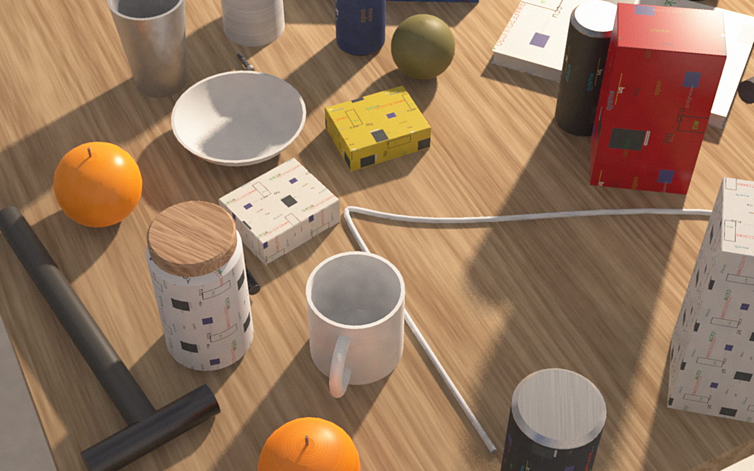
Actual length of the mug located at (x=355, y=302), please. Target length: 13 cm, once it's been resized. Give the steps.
Depth ~ 95.8 cm
Edge pixels: (355, 251), (355, 384)
Apparent size = 384 - 251 = 133 px
Focal length ~ 1160 px
Real size = depth * apparent size / focal length = 95.8 * 133 / 1160 = 11.0 cm
